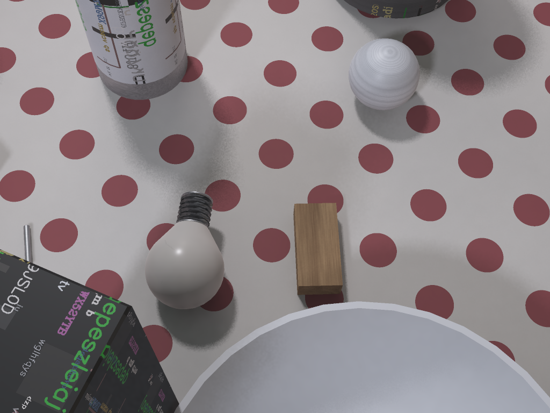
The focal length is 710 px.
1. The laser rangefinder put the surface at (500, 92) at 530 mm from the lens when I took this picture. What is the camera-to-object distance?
530 mm
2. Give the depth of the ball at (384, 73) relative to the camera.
approx. 480 mm
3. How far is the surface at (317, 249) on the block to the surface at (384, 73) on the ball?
approx. 128 mm
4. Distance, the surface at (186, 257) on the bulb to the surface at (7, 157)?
approx. 171 mm
